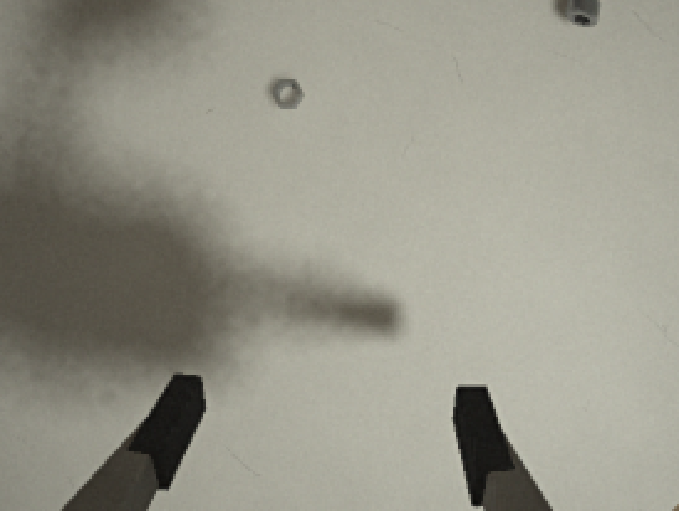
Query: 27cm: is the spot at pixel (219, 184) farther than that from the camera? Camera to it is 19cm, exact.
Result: no
